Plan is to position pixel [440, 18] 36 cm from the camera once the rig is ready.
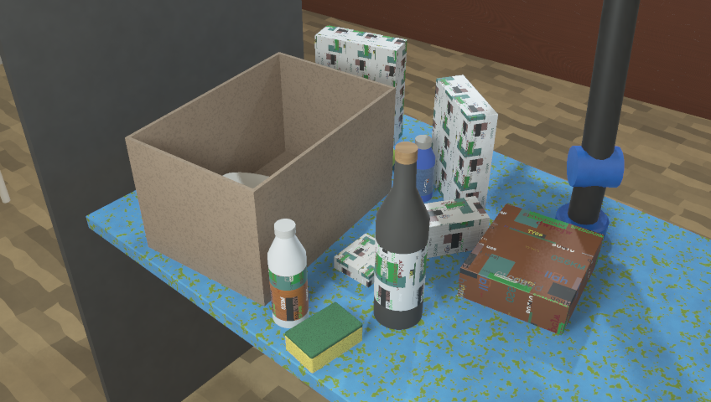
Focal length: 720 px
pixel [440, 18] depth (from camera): 373.1 cm.
